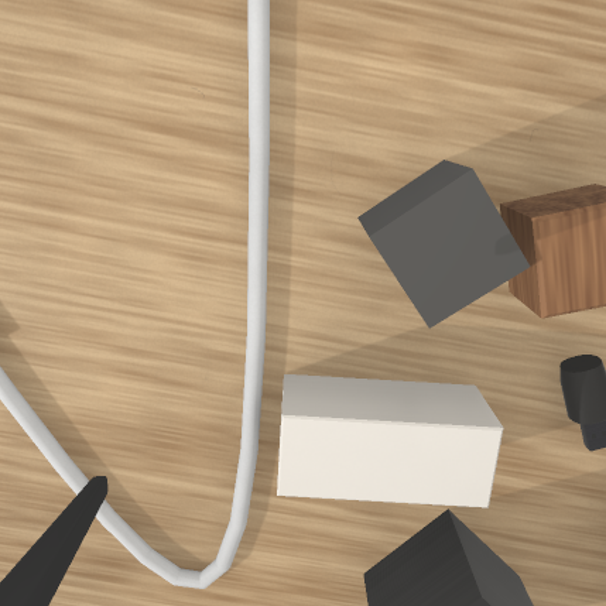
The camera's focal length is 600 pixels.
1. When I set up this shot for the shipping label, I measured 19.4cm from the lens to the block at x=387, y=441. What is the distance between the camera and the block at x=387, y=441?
19.4cm.
